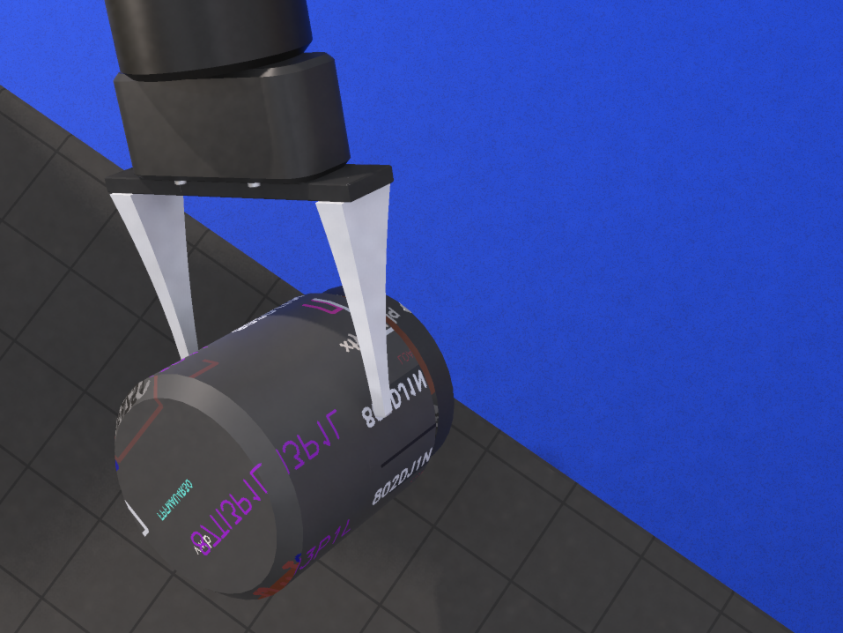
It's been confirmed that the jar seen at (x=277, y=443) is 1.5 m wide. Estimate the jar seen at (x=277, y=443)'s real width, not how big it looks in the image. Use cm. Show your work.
1.5 m can't be right, so I'll go by the picture.
Depth: about 43.3 cm
Endpoints: (230, 333), (344, 537)
Size in pixels = sqrt((344 - 230)^2 + (537 - 333)^2) = 234 px
Focal length: about 1240 px
True size = depth * size in pixels / focal length = 43.3 * 234 / 1240 = 8.2 cm
